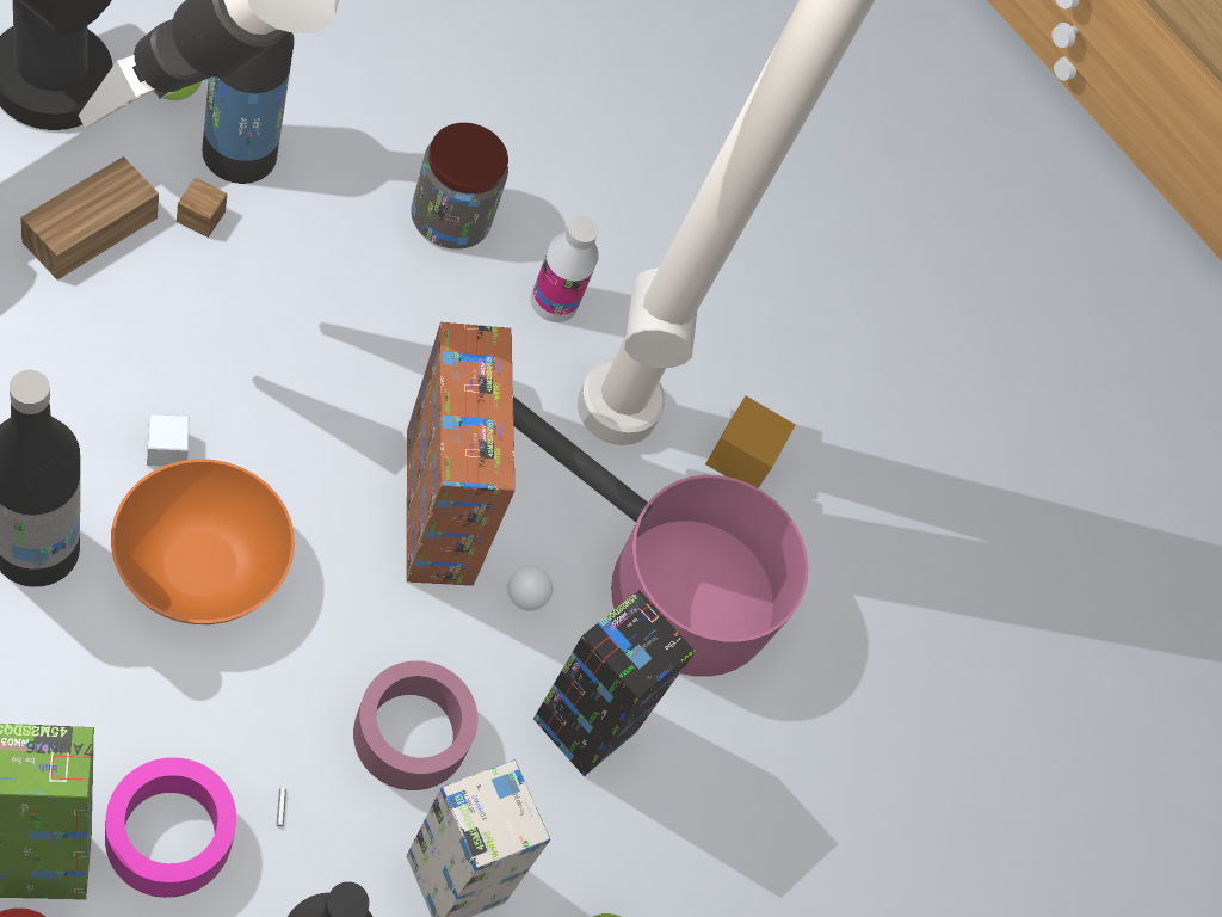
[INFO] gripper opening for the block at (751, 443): 0.06 m
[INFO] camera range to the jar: 1.93 m
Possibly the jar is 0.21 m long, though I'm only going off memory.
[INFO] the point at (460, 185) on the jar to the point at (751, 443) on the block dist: 0.38 m
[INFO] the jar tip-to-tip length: 0.13 m
